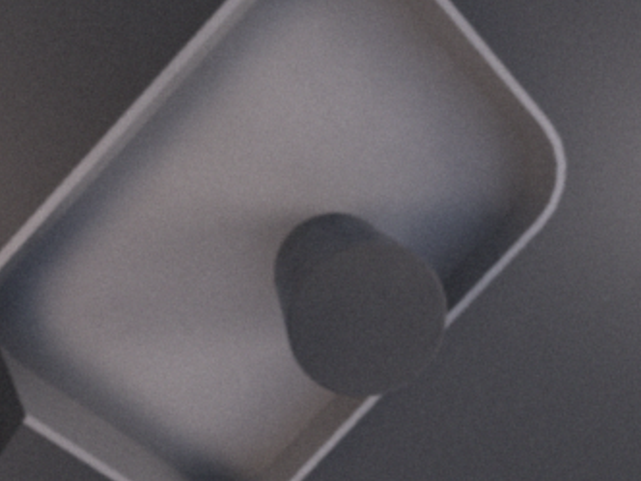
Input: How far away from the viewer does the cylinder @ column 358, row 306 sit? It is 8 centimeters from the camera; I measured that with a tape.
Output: 8 centimeters
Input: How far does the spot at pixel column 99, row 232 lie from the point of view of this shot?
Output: 10.4 centimeters
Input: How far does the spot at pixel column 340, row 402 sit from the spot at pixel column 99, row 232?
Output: 6.1 centimeters
